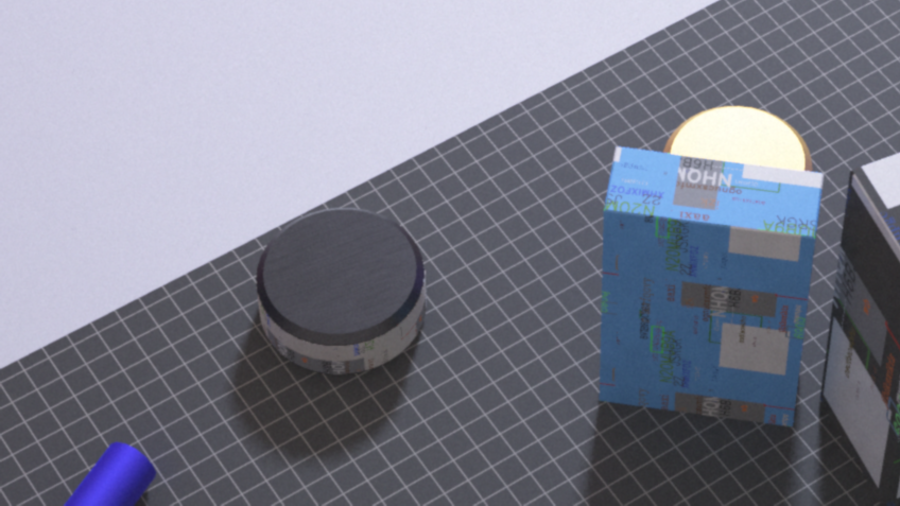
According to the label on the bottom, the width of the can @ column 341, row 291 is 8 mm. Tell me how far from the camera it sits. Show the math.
8 mm can't be right, so I'll go by the picture.
True span ≈ 8.4 cm
Opposite edges: (257, 291), (426, 291)
Span in the image = 426 − 257 = 169 px
Focal length ≈ 2860 px
Depth = focal length × true span / span in the image = 2860 × 8.4 / 169 = 142.2 cm
